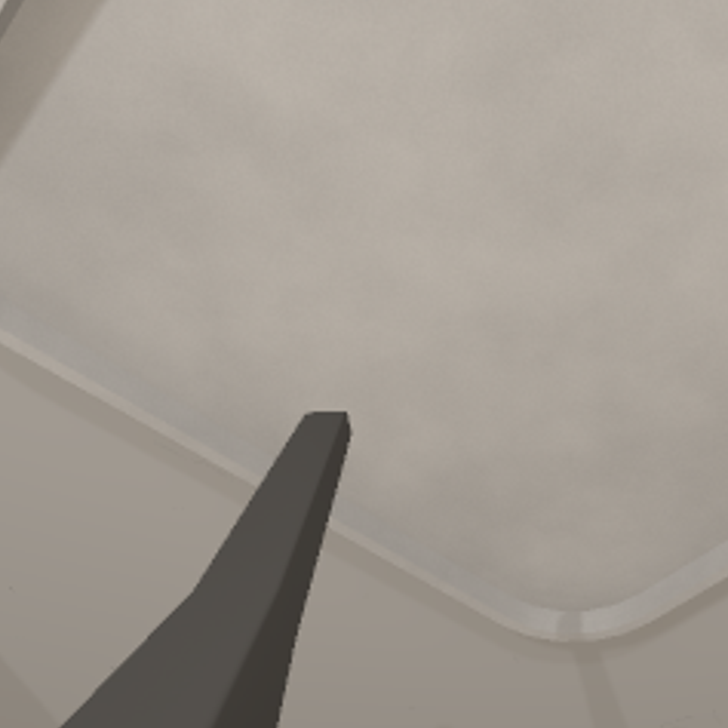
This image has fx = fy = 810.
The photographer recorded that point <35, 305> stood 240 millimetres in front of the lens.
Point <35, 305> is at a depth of 240 millimetres.
